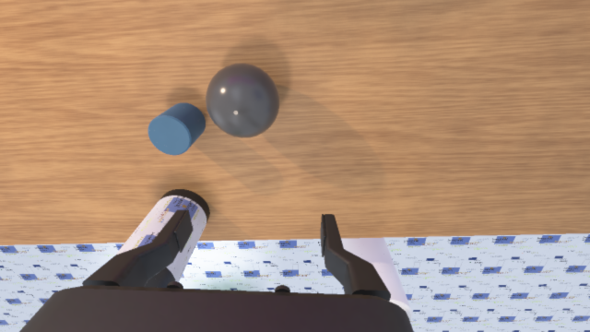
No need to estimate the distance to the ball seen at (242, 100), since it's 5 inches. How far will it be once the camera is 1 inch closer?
4 inches

